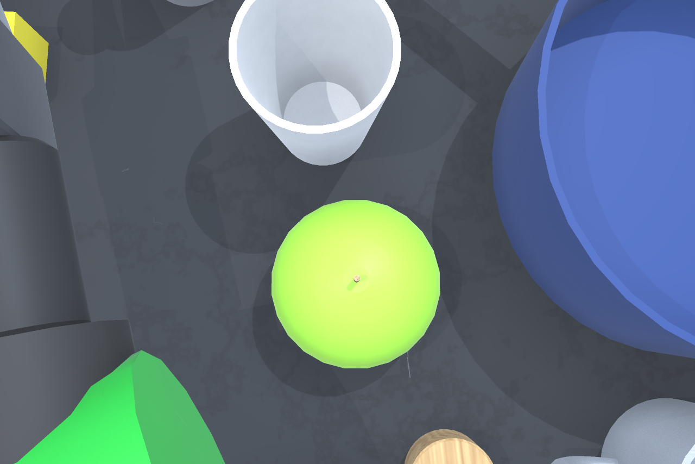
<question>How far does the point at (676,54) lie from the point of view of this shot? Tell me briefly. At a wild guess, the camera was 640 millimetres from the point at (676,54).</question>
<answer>428 millimetres.</answer>
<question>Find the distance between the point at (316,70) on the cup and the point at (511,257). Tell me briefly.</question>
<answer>roughly 137 millimetres</answer>
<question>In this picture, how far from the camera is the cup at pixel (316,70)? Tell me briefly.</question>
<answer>Close to 411 millimetres.</answer>
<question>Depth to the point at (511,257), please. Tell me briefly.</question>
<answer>The camera is 420 millimetres from the point at (511,257).</answer>
